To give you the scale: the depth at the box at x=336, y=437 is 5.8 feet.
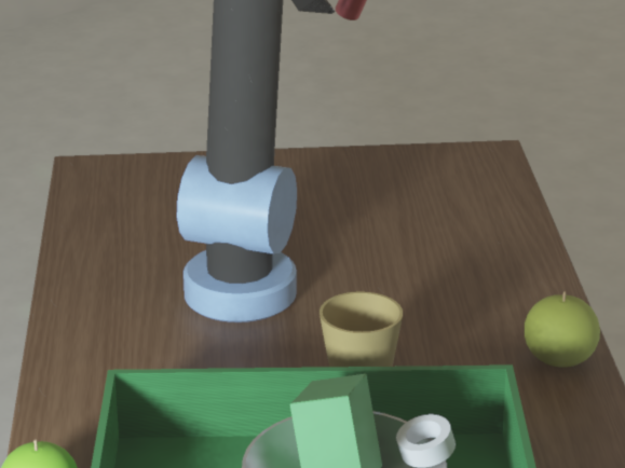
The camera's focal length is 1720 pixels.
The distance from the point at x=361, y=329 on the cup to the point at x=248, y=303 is 0.6 feet.
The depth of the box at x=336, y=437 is 5.8 feet.
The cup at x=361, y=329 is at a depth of 6.9 feet.
